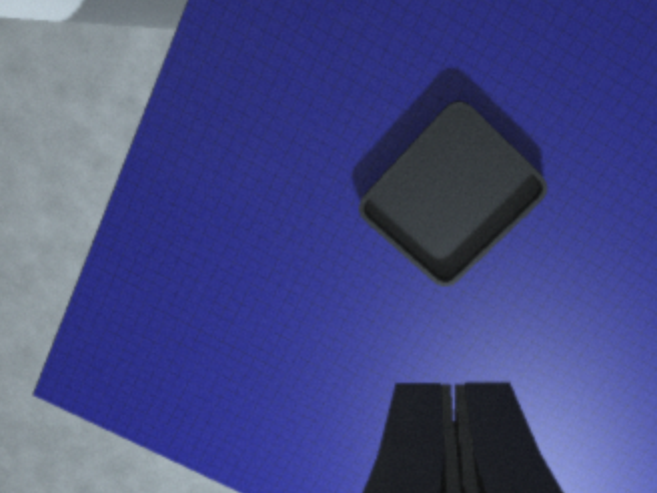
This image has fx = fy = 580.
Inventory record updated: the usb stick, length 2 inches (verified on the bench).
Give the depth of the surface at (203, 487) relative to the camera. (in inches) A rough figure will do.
About 59 inches
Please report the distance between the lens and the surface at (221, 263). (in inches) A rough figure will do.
About 17 inches
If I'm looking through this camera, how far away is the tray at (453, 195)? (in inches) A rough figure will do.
About 15 inches
